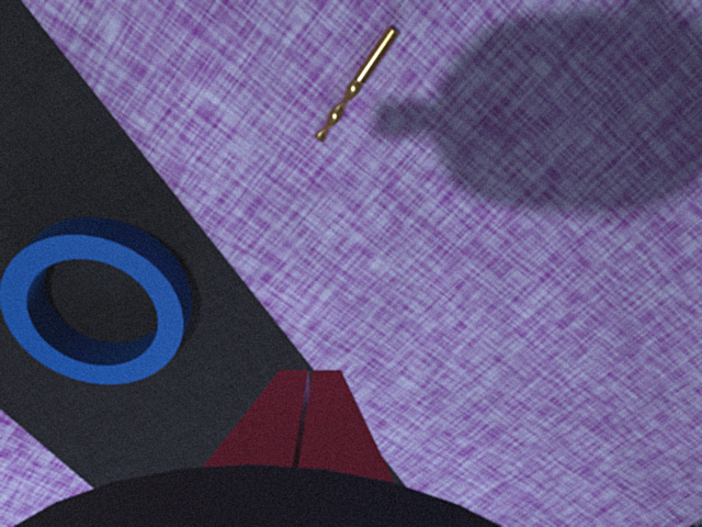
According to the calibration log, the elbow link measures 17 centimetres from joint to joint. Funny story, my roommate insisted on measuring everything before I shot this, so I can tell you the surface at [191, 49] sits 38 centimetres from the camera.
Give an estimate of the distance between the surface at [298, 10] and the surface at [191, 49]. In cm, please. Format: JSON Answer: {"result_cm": 7.5}
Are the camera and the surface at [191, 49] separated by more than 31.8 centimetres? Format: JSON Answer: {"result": true}
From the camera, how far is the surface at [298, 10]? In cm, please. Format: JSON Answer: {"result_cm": 37}
